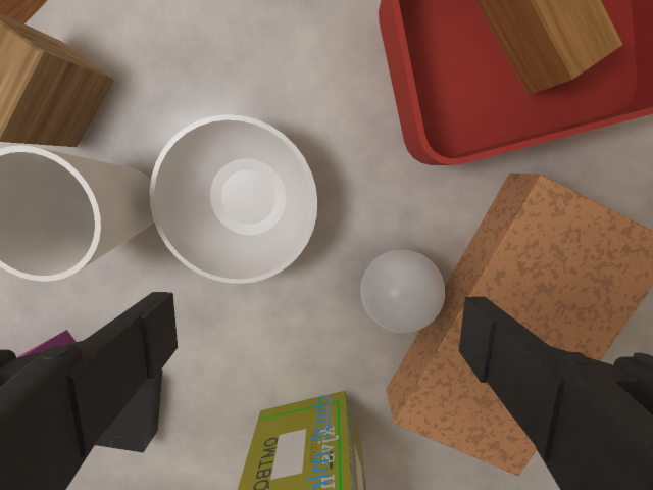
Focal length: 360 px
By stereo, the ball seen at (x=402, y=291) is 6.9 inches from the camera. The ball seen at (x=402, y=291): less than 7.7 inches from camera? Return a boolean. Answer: true
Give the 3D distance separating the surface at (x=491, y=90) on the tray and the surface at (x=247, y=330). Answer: It comes to 7.8 inches.
